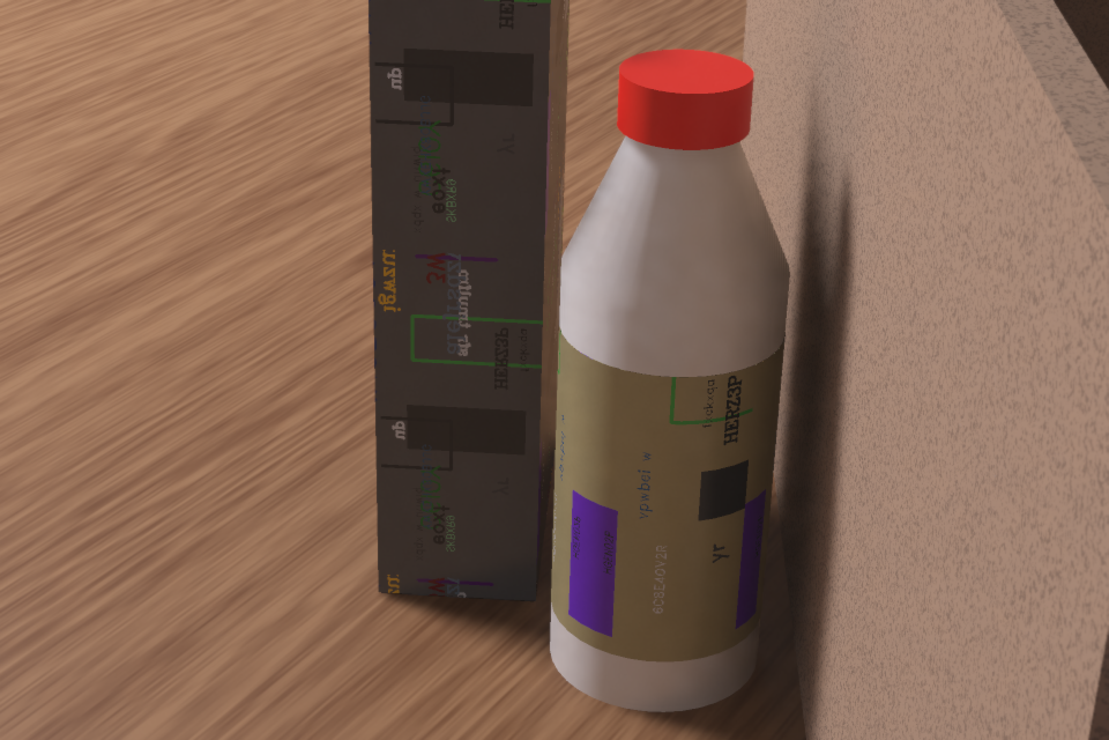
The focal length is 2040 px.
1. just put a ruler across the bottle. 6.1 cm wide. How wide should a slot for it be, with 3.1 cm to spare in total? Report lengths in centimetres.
9.2 cm
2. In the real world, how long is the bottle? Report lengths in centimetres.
18.9 cm
